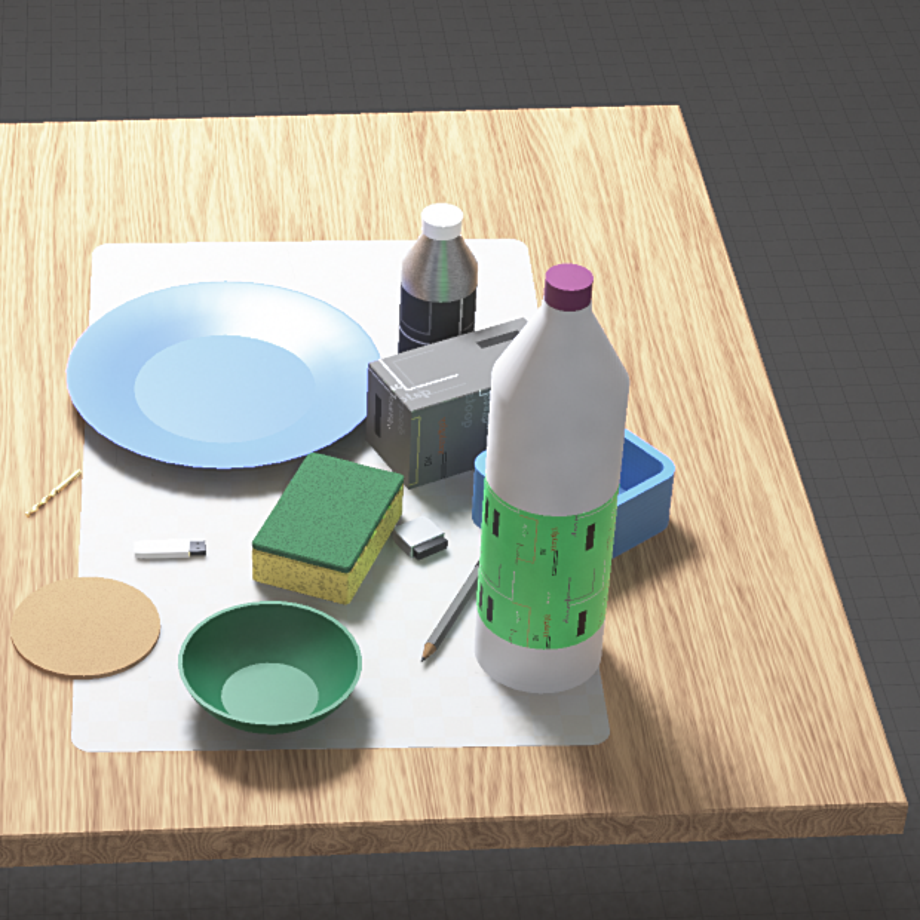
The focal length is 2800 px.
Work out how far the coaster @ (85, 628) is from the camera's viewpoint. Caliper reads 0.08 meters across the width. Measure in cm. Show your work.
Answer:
Real span = 8.0 cm (your figure)
Edge pixels: (11, 627), (159, 627)
Apparent span = 159 - 11 = 148 px
Depth = focal length * real span / apparent span = 2800 * 8.0 / 148 = 151.4 cm
